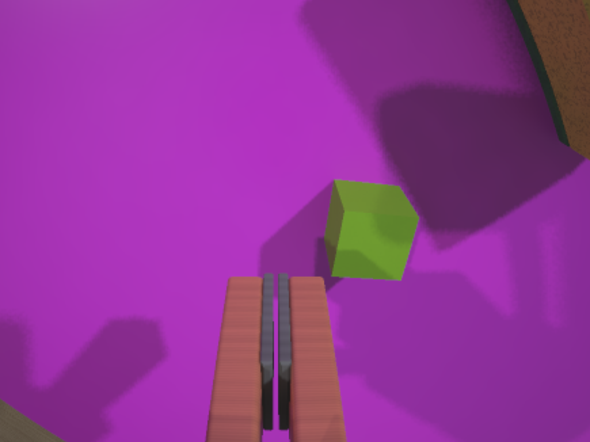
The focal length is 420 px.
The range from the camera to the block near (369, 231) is 12 centimeters.
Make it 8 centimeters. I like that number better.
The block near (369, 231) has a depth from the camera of 12 centimeters.
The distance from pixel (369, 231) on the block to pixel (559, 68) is 7 centimeters.
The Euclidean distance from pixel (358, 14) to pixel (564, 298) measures 15 centimeters.
